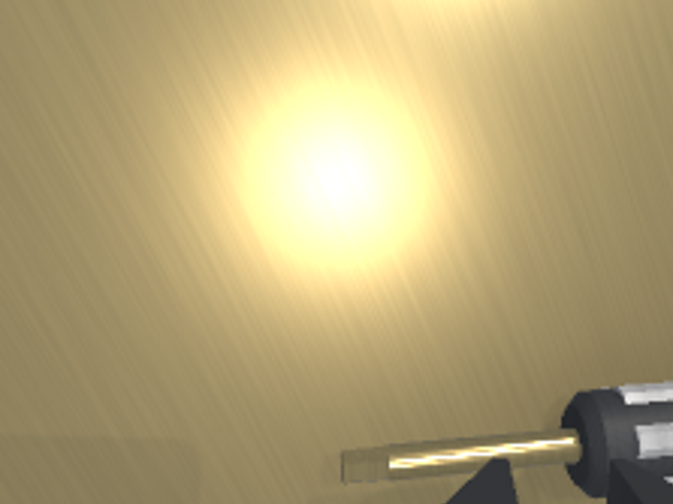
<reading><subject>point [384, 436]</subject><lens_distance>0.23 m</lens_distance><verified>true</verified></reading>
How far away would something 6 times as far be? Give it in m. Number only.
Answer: 1.38
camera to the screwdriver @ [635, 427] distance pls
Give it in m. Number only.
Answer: 0.201
